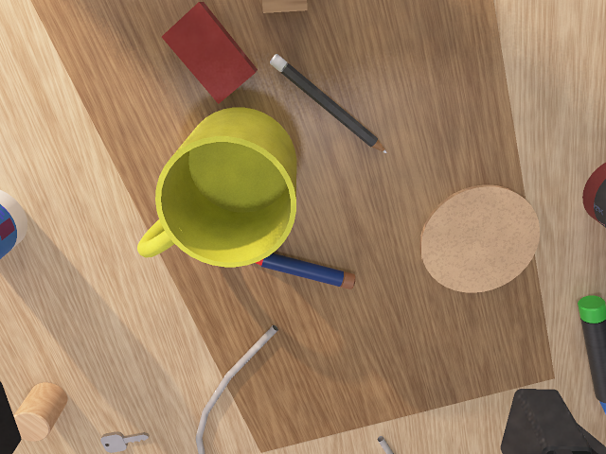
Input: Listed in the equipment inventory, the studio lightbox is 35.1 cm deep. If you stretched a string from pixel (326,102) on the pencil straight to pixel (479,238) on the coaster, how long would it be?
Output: 15.1 cm
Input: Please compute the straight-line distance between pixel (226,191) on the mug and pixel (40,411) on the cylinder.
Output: 23.5 cm
